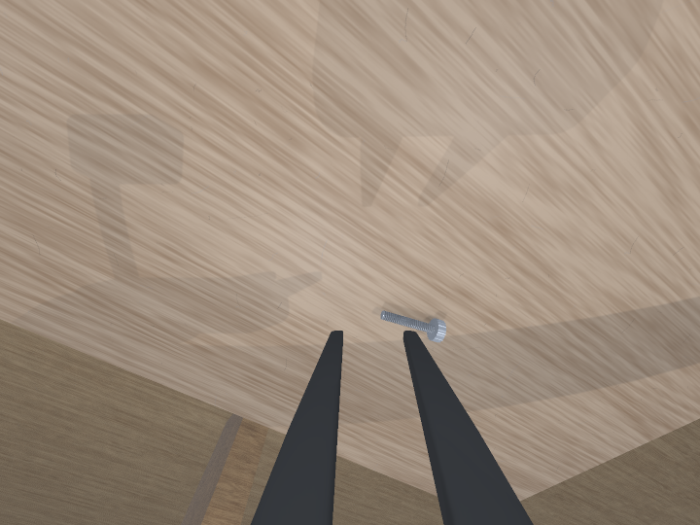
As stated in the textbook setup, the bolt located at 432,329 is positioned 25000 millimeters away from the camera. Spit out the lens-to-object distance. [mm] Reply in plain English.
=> 25000 millimeters can't be right. It looks like about 272 millimeters.
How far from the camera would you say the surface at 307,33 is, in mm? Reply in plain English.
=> About 178 millimeters.
